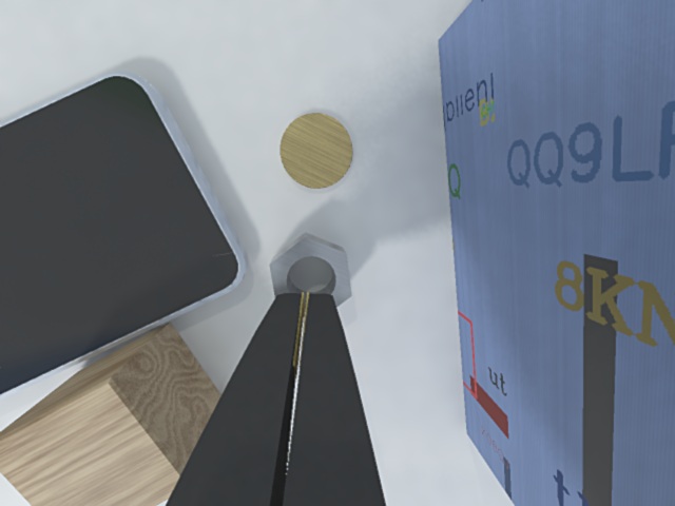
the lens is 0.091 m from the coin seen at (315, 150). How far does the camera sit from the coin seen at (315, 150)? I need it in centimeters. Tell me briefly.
I'll go with the given 9.1 centimetres.
